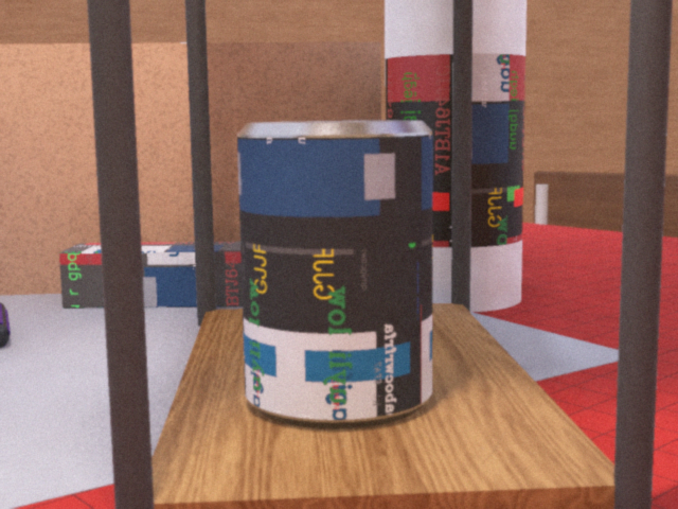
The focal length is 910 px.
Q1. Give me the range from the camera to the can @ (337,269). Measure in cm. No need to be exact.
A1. roughly 32 cm

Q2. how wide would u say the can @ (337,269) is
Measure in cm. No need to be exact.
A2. roughly 7 cm

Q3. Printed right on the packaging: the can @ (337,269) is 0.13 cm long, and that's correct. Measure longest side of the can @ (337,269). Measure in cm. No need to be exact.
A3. It looks closer to 11 cm, so I'd double-check that 0.13 cm.

